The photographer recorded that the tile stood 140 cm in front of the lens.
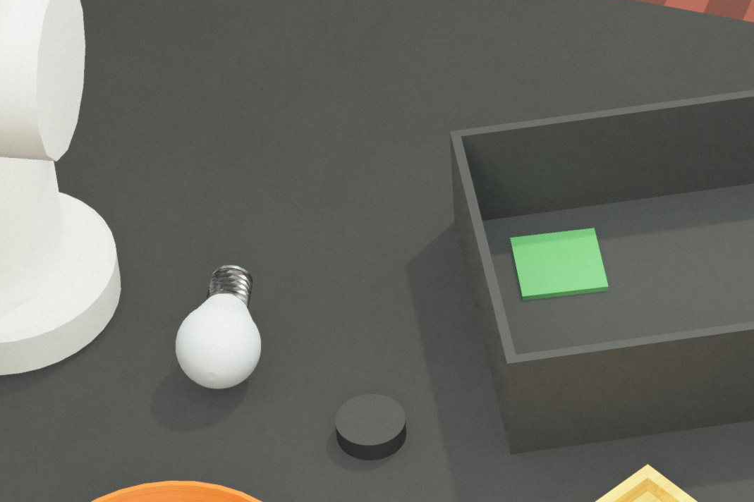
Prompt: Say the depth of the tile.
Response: 140 cm

